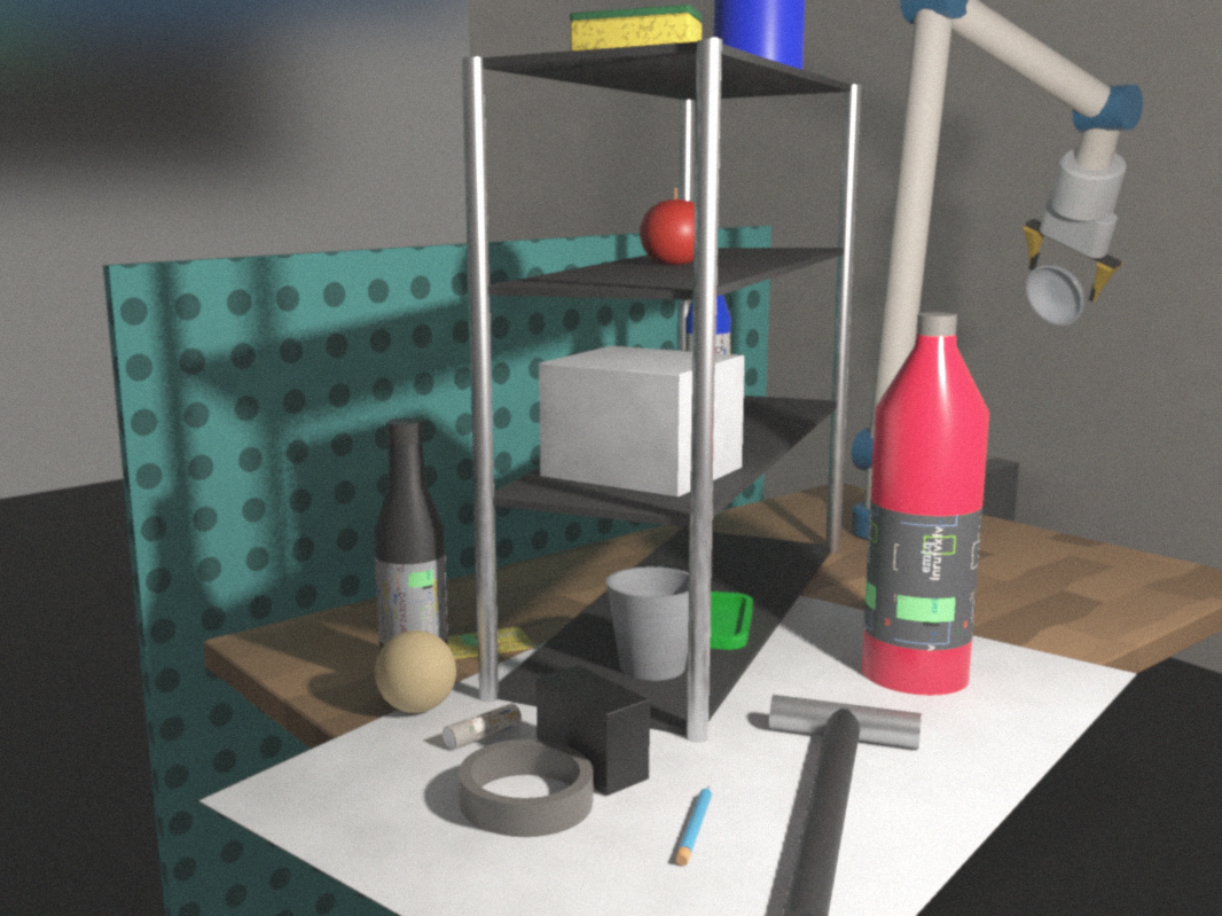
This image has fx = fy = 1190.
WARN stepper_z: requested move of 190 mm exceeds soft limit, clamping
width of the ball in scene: 64 mm.
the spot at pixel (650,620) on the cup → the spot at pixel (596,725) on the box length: 177 mm.
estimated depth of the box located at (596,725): 834 mm.
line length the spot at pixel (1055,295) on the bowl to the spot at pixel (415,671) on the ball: 1116 mm.
